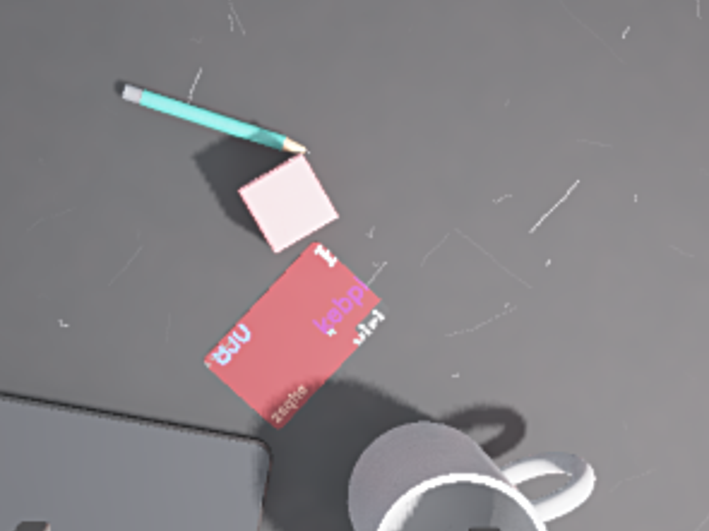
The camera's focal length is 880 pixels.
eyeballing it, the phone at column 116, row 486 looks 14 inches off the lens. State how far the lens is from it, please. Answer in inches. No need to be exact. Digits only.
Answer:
18
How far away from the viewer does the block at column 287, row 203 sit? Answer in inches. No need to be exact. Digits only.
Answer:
16
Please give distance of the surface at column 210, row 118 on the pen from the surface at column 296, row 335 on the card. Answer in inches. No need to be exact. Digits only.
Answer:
5
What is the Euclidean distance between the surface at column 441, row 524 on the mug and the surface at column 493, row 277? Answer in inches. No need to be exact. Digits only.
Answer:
5
